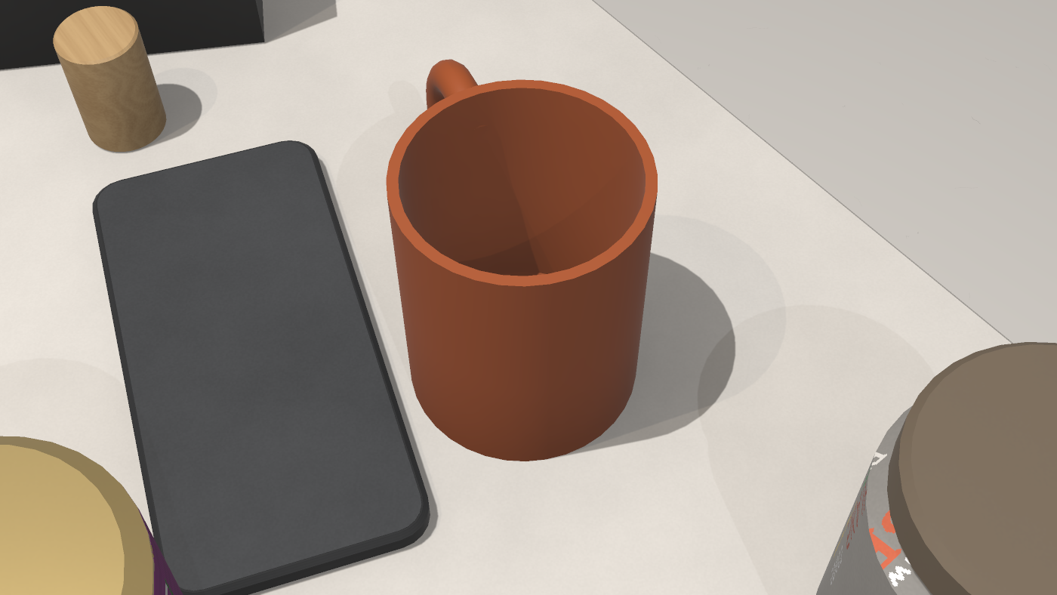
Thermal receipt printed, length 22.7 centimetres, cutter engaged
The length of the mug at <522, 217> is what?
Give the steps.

Depth ≈ 36.5 cm
Endpoints: (489, 456), (534, 80)
Span in pixels = √((534 − 489)² + (456 − 80)²) = 379 px
Focal length ≈ 1350 px
Physical span = depth × span in pixels ÷ focal length = 36.5 × 379 ÷ 1350 = 10.2 cm
